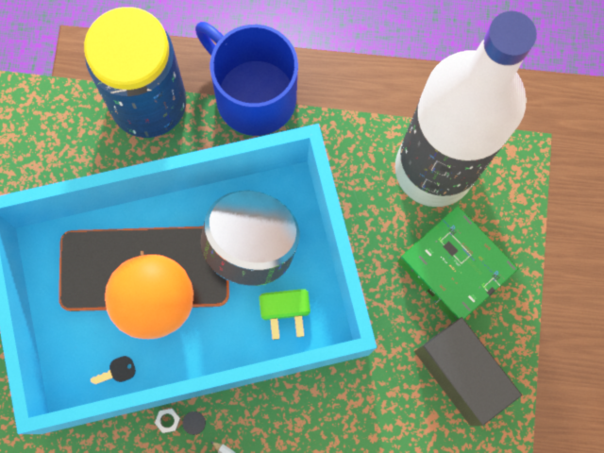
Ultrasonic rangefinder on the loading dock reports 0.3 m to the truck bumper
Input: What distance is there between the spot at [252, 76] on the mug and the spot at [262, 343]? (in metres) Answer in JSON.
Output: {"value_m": 0.256}
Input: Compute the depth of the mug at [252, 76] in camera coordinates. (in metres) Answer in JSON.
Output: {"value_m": 0.891}
